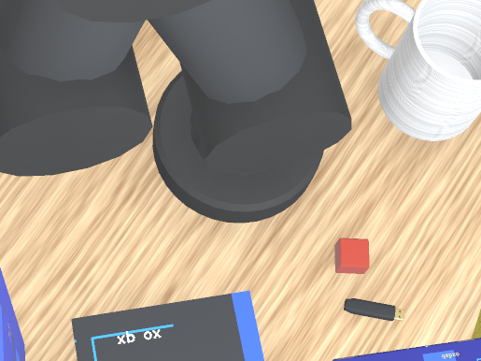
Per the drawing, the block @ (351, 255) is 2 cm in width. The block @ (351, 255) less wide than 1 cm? No
